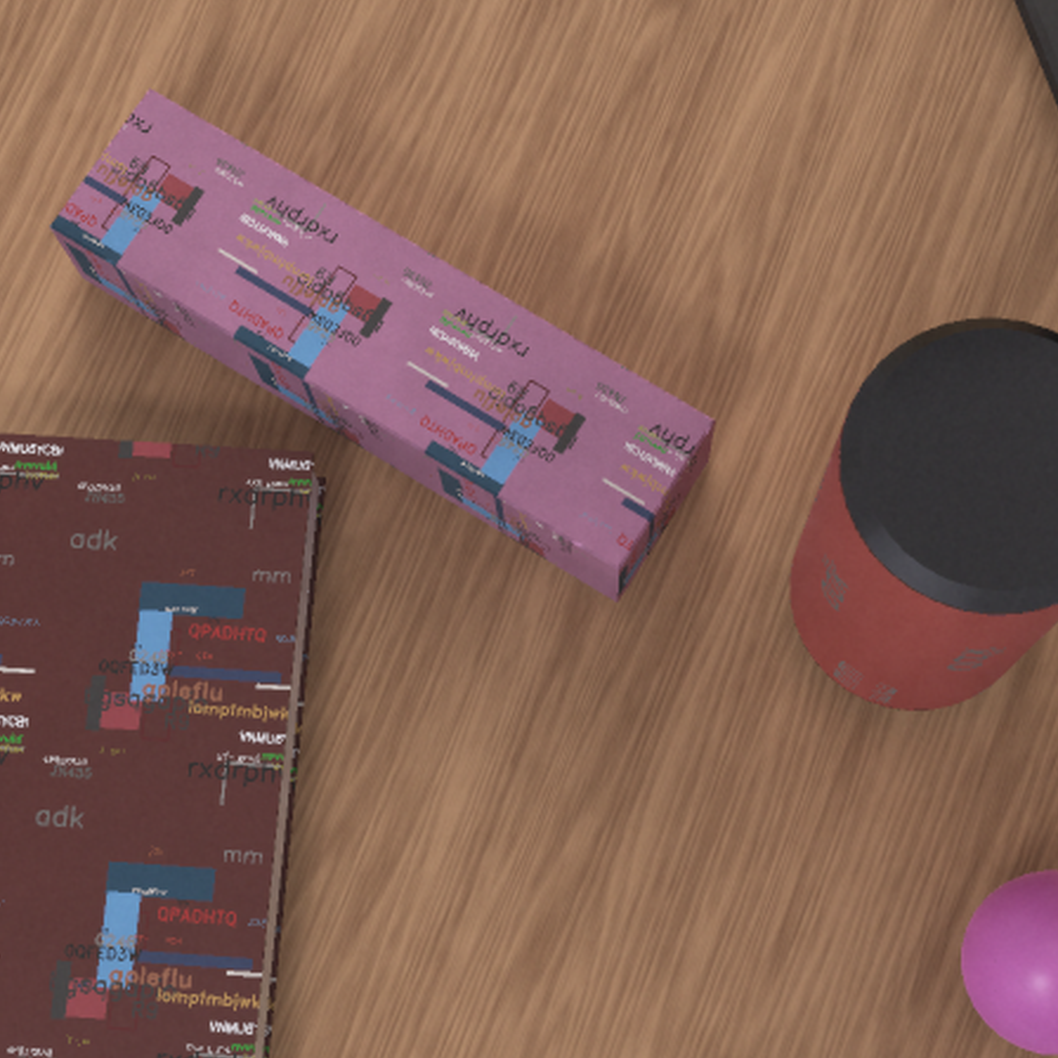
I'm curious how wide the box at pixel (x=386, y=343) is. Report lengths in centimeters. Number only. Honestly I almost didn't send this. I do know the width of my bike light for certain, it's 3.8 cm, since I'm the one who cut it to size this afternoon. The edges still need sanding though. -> 5.4
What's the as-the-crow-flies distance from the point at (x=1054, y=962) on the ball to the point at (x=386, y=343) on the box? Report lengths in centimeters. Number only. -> 23
